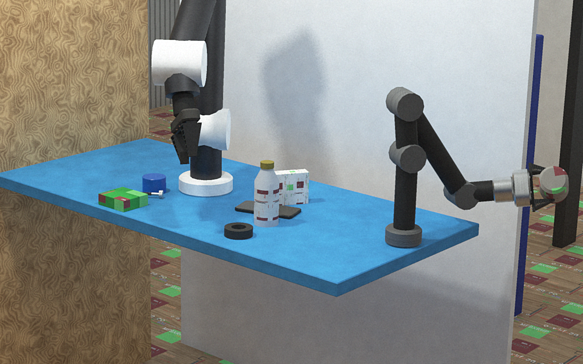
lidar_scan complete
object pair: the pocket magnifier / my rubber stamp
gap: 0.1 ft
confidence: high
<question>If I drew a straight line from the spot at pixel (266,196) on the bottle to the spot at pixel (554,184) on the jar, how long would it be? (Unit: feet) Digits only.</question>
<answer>2</answer>
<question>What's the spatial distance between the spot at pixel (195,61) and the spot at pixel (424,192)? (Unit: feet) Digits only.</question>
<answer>2.4</answer>
